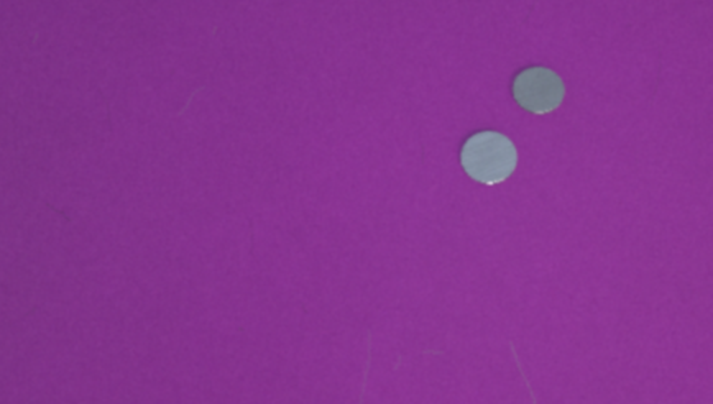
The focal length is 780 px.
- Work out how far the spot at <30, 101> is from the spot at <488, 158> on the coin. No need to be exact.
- 23 centimeters
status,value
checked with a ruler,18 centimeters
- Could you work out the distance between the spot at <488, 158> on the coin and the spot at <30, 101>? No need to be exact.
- 18 centimeters
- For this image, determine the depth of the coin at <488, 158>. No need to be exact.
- 28 centimeters
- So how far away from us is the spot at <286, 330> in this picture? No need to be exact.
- 27 centimeters
